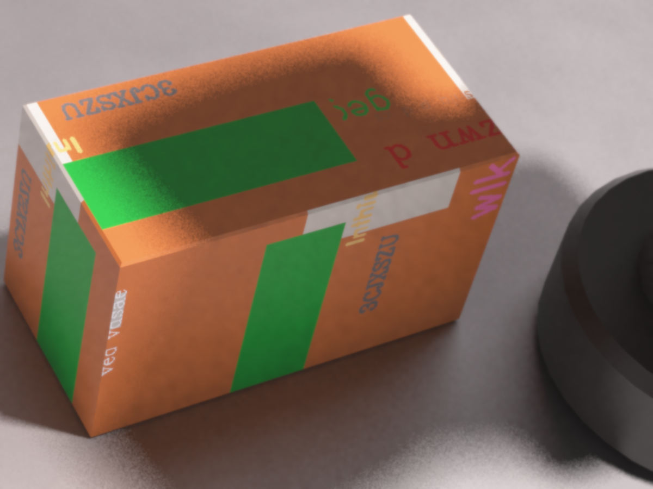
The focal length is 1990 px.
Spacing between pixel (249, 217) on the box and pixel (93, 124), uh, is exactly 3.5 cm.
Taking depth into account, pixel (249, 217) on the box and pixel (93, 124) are 3.5 cm apart.
